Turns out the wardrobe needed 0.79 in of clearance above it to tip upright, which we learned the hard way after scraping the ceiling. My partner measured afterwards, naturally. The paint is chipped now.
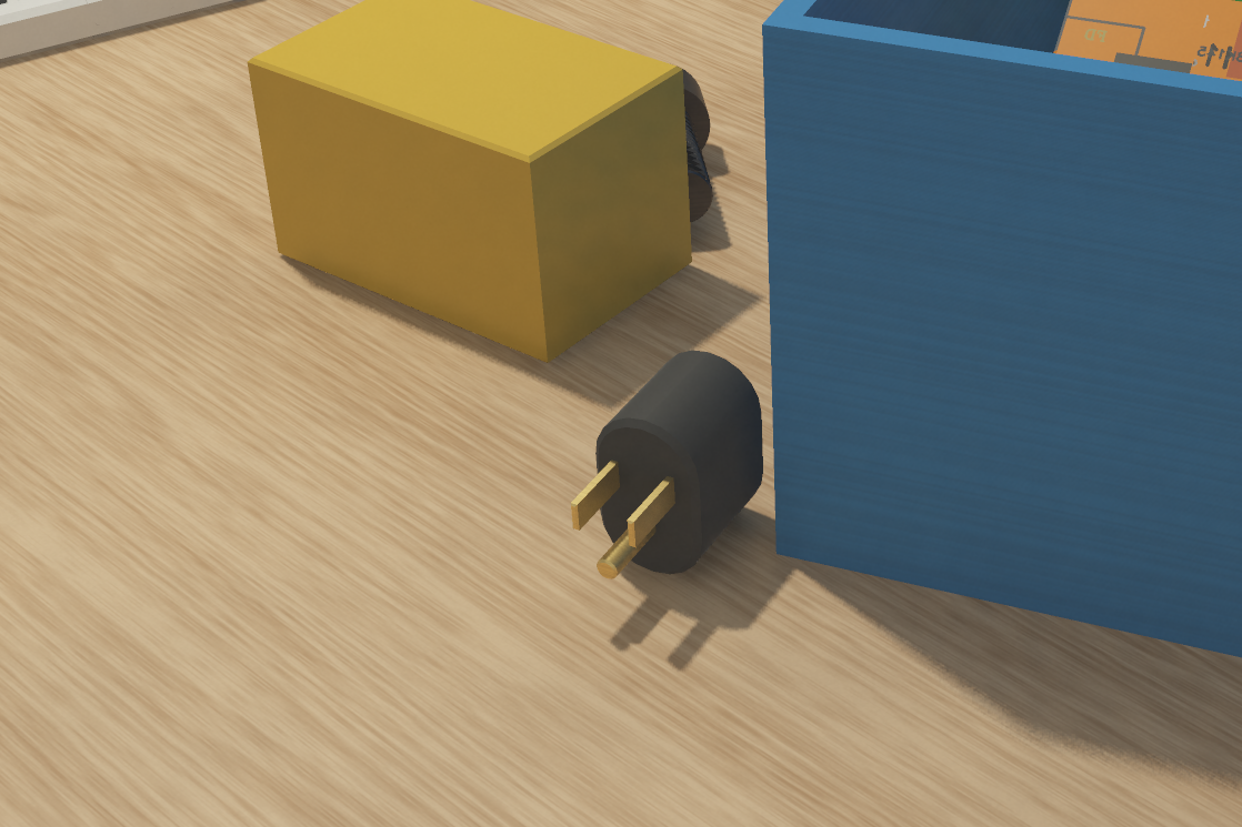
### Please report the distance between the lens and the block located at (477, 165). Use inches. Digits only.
21.2

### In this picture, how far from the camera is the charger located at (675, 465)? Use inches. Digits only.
18.7

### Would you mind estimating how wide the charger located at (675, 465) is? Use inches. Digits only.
1.7

